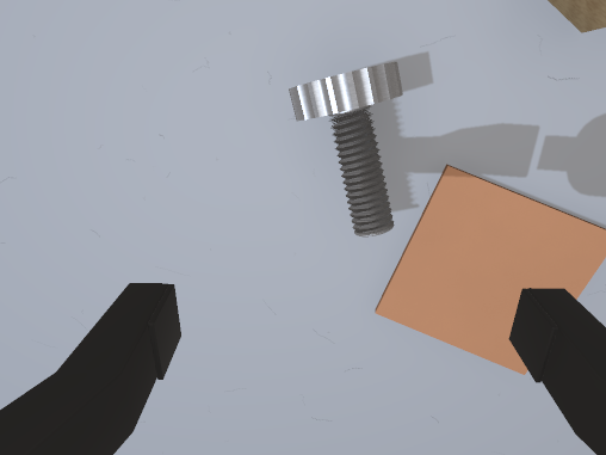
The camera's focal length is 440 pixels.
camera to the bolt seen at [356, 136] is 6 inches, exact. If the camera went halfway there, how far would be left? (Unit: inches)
3

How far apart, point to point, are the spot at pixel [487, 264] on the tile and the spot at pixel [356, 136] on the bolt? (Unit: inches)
3.2

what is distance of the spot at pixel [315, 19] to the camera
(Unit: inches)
6.6

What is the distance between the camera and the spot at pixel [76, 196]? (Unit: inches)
8.3

